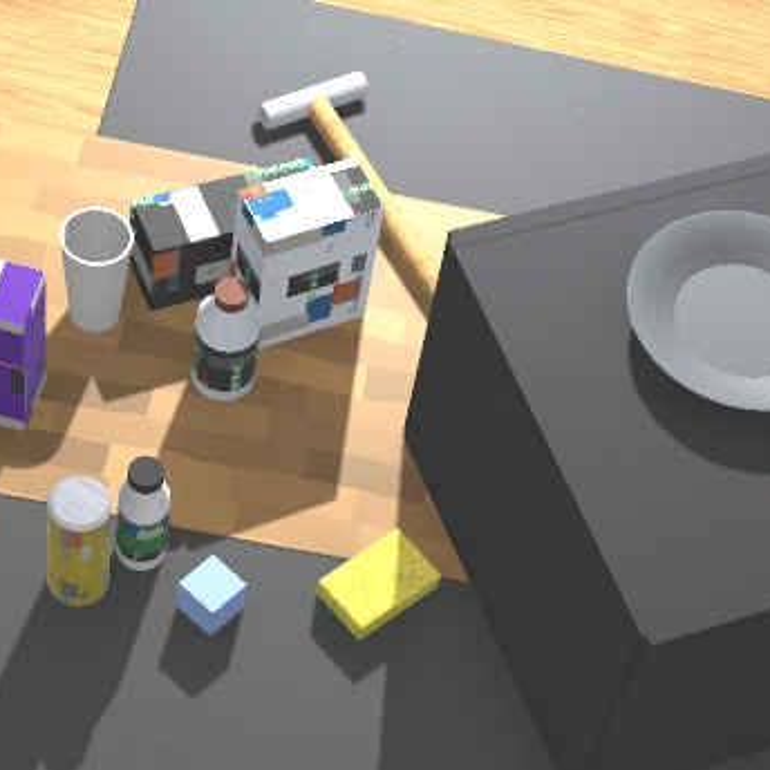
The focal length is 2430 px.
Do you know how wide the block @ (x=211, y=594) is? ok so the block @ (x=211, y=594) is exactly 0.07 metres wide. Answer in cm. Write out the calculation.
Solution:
Real size = 7.0 cm (your figure)
There's nothing to calculate: the width is 7.0 cm.
